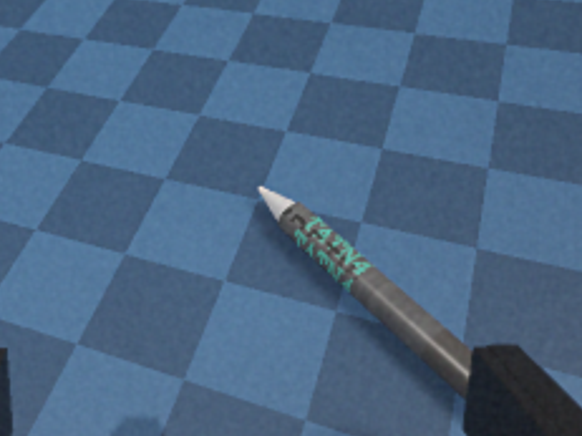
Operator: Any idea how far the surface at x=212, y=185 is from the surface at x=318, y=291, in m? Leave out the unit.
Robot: 0.044
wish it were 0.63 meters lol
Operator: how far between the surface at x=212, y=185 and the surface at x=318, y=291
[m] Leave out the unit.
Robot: 0.044
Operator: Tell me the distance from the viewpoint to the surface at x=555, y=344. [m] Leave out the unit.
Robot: 0.167
